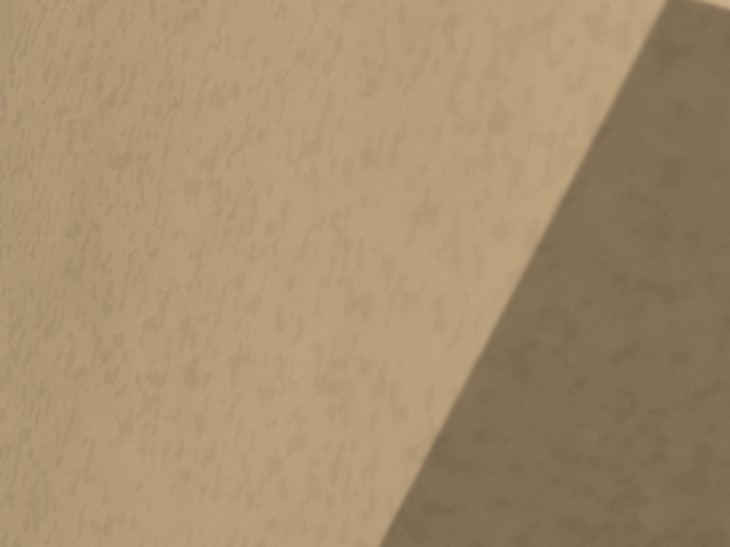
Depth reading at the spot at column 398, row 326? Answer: 297mm.
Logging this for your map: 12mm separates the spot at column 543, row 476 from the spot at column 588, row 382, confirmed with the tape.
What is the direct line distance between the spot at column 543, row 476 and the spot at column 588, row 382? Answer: 12mm.
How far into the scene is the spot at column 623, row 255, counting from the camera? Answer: 265mm.
